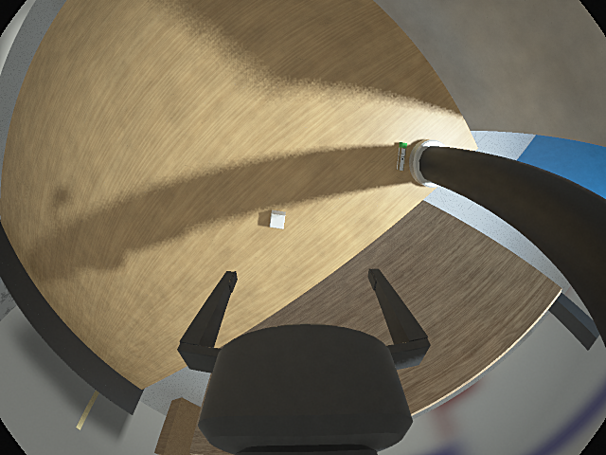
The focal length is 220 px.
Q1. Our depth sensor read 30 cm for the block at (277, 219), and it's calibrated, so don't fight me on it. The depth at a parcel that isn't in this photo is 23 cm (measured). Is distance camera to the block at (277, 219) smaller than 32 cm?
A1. Yes.

